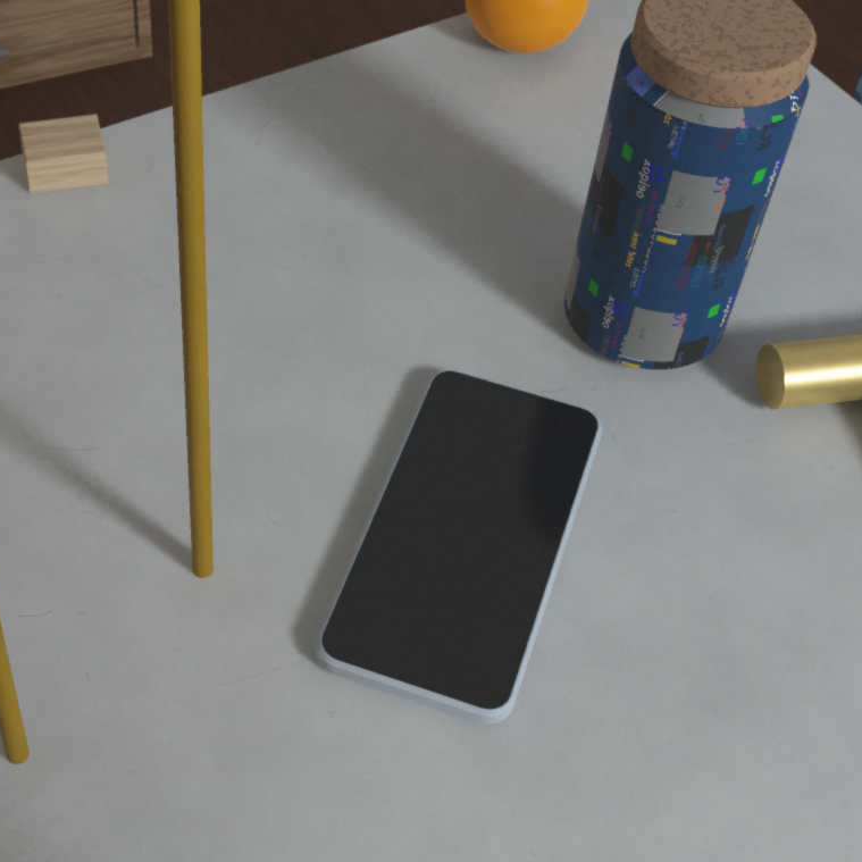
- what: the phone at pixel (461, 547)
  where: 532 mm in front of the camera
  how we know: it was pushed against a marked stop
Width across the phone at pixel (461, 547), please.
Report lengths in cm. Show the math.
Distance = 53.2 cm, as given
Endpoints: (371, 512), (555, 573)
Apparent span = √((555 − 371)² + (573 − 512)²) = 194 px
Focal length ≈ 1520 px
True span = distance × apparent span / focal length = 53.2 × 194 / 1520 = 6.8 cm
